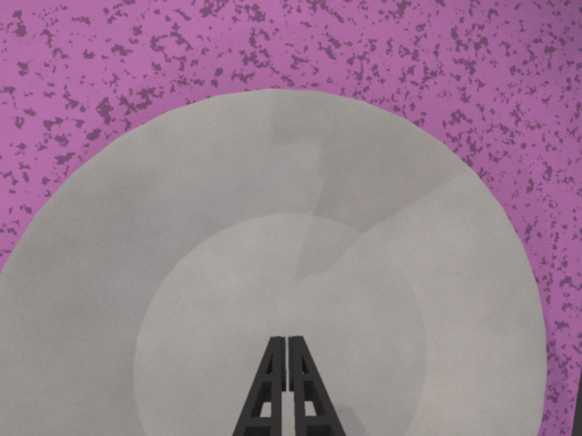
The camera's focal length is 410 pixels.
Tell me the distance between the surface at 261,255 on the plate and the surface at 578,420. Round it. 32 centimetres or so.
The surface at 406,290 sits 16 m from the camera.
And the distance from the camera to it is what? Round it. I think there's been a mix-up: it looks like 16 centimetres, not 16 m.
